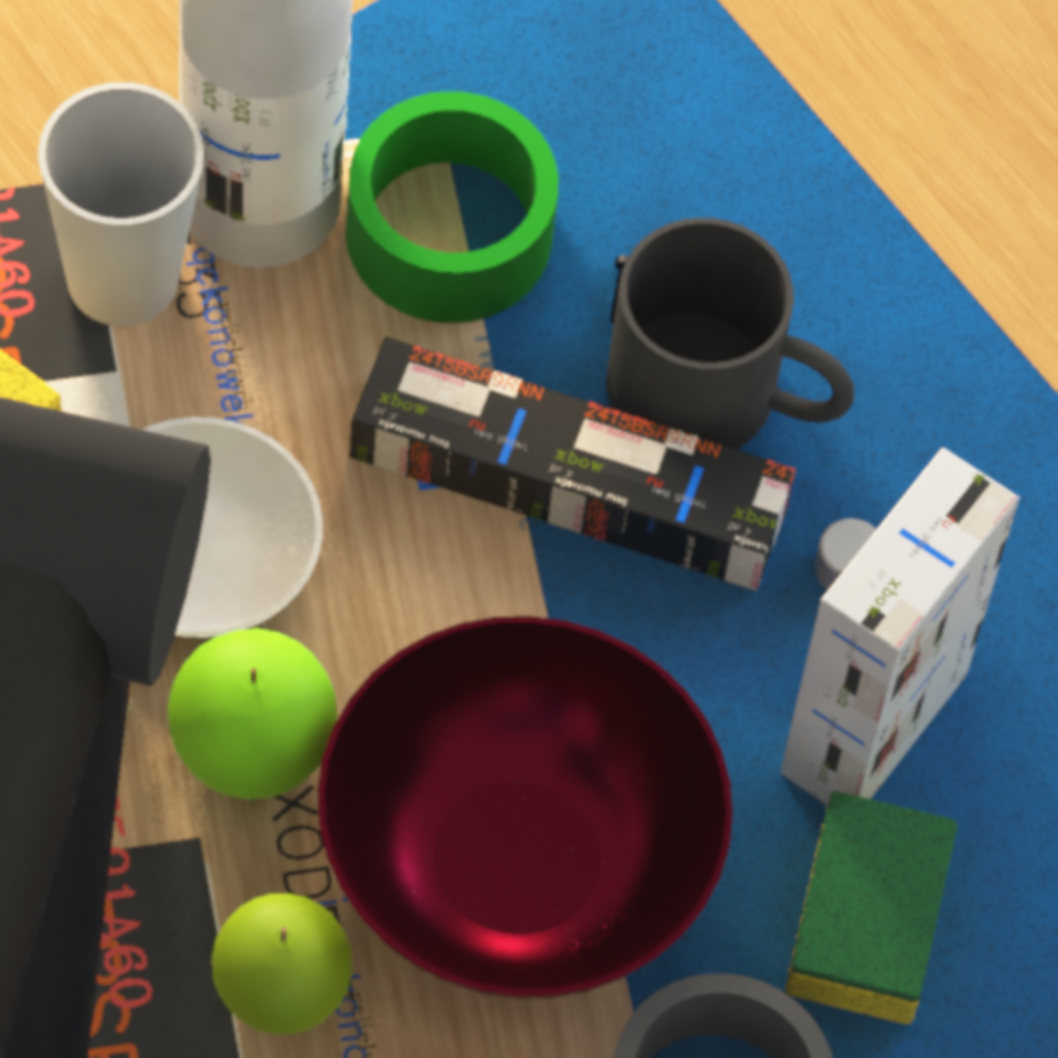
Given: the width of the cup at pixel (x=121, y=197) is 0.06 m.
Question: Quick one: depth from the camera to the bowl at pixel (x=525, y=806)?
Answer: around 2.2 m

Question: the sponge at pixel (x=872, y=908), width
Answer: around 0.05 m

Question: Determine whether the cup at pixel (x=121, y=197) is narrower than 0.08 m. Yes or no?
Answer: yes

